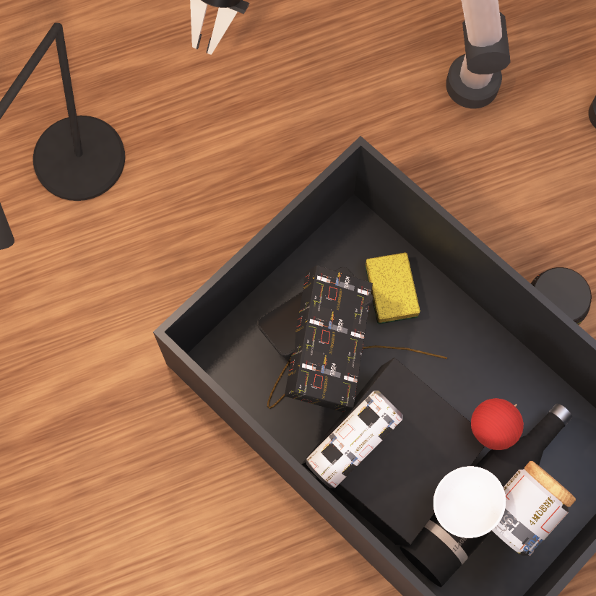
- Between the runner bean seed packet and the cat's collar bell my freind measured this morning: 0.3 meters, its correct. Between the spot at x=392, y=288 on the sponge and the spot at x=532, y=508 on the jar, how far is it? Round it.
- 0.4 meters
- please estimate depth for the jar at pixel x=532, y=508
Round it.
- 1.4 meters
